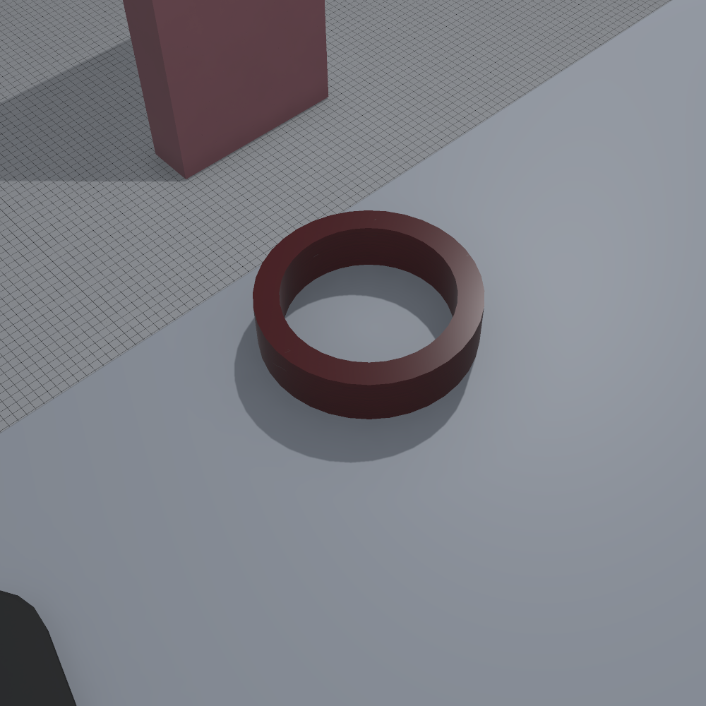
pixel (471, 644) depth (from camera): 14.5 inches
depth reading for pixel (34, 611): 14.6 inches
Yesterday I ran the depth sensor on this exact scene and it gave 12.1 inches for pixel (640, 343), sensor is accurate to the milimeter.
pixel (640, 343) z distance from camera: 12.1 inches
